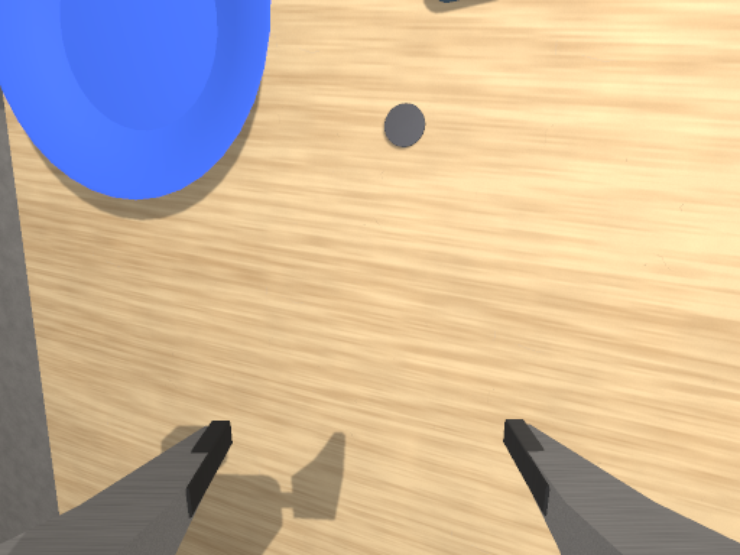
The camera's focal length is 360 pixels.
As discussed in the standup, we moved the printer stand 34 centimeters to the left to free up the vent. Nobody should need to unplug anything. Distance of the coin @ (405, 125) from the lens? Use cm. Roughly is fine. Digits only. 22
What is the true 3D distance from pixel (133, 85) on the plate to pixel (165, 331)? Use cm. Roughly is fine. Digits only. 19
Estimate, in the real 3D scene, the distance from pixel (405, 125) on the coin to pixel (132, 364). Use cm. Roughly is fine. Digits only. 32
